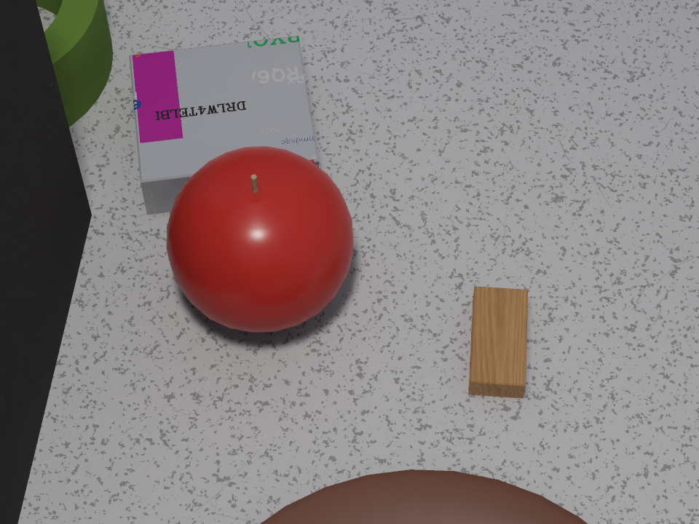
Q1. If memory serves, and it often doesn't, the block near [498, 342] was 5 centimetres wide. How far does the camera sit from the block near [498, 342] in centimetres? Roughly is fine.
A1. approximately 71 centimetres

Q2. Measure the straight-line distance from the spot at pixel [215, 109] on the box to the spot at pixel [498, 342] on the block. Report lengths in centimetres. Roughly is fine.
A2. approximately 17 centimetres

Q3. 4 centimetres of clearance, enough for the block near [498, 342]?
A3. yes

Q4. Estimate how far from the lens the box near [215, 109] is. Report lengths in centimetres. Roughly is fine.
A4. approximately 76 centimetres

